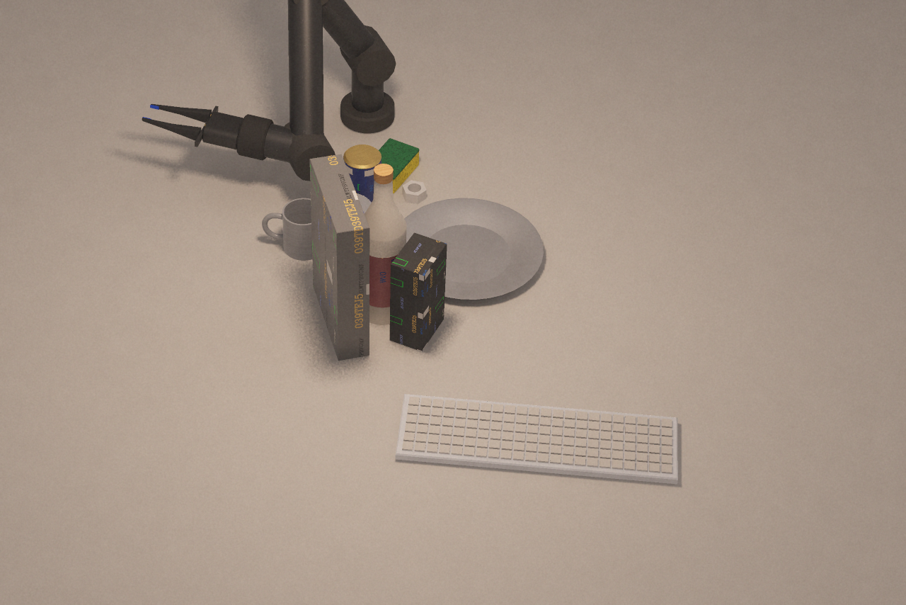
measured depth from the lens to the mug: 10 ft
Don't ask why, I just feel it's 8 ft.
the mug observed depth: 10 ft
